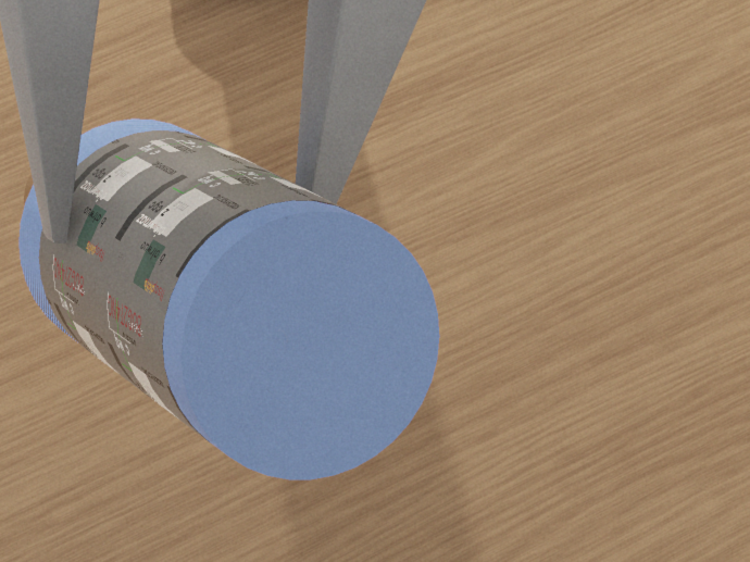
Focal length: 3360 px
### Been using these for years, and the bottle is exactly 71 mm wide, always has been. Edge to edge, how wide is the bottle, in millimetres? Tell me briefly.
71 mm wide.

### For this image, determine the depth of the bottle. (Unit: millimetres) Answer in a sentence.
It's 886 mm away.

